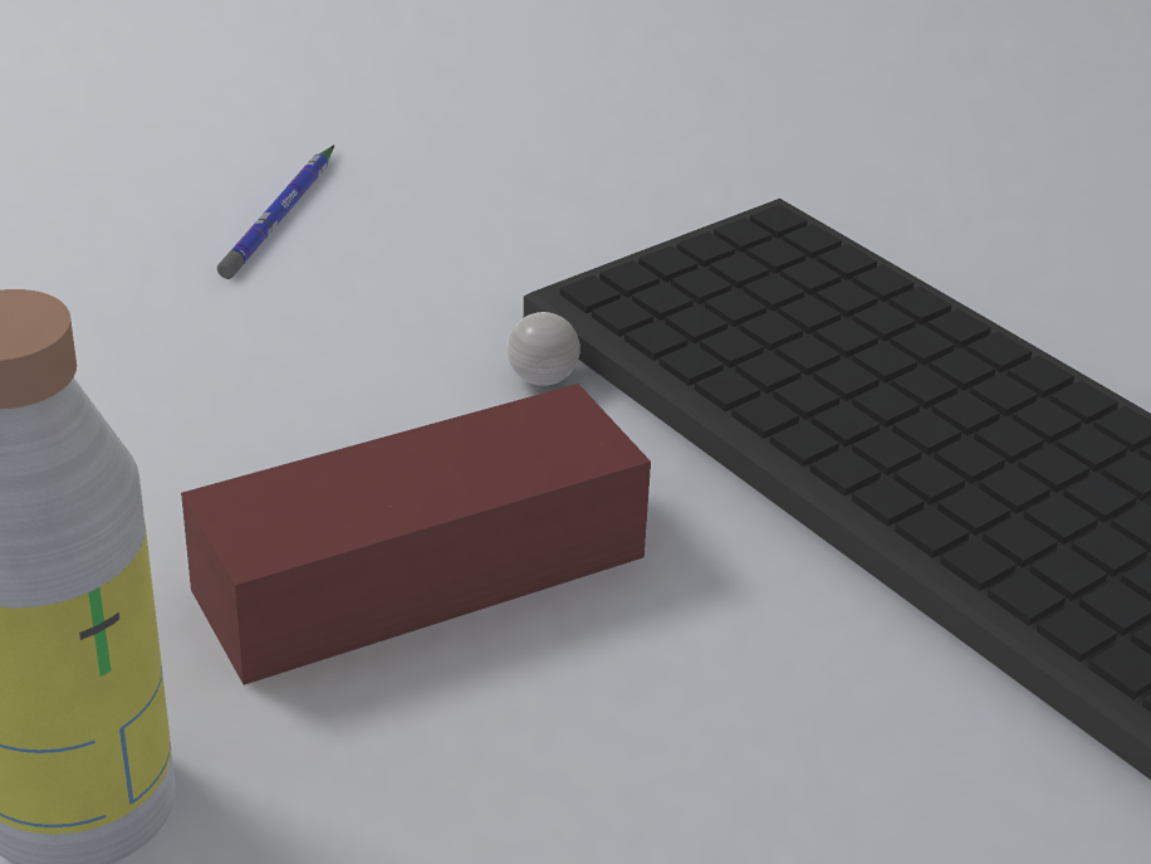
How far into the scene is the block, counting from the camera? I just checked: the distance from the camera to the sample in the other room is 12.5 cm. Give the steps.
Real size: about 5.9 cm
Endpoints: (395, 434), (446, 619)
Size in the image = sqrt((446 - 395)^2 + (619 - 434)^2) = 192 px
Focal length: about 1920 px
Depth = focal length * real size / size in the image = 1920 * 5.9 / 192 = 59.0 cm
